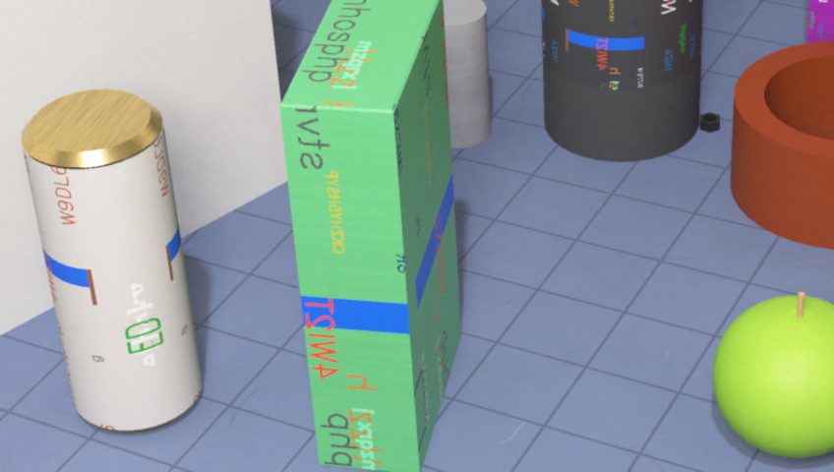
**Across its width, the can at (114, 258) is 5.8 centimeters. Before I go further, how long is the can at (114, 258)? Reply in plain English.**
15.6 centimeters end to end.

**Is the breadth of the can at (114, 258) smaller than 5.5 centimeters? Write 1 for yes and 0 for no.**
0

